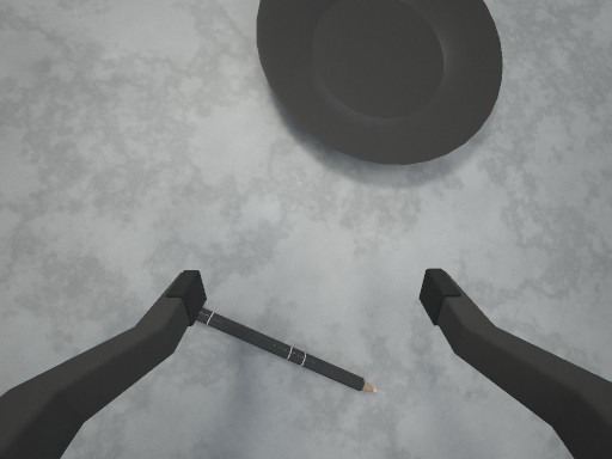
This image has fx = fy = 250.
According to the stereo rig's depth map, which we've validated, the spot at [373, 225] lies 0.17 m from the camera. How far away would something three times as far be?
0.51 m

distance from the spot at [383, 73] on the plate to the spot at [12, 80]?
0.24 m

